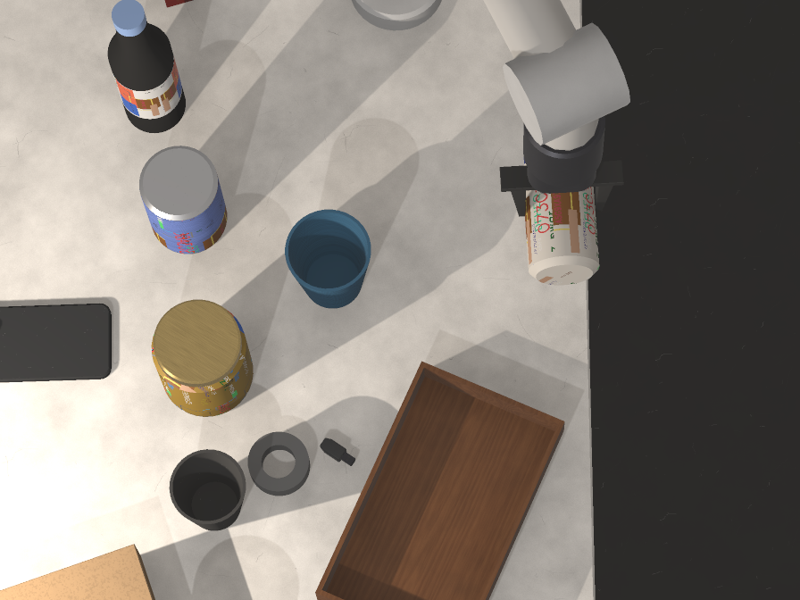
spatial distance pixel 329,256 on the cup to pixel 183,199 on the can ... 0.17 metres
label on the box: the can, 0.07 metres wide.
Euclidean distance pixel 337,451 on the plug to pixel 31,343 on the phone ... 0.3 metres
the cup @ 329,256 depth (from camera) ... 2.78 metres
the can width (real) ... 0.07 metres
